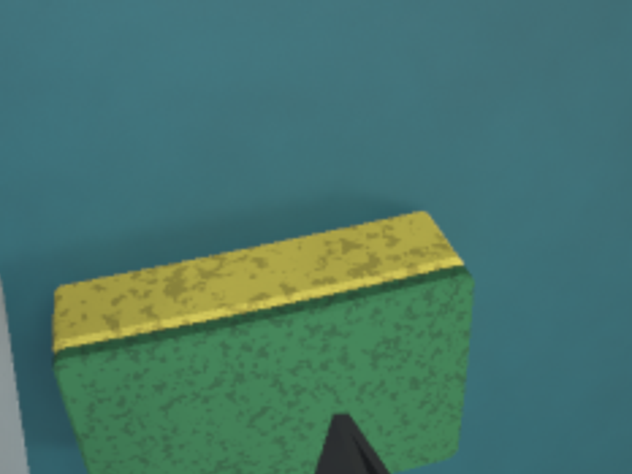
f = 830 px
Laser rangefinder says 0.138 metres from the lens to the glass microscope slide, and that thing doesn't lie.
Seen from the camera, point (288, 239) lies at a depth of 0.211 metres.
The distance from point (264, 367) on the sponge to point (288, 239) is 0.037 metres.
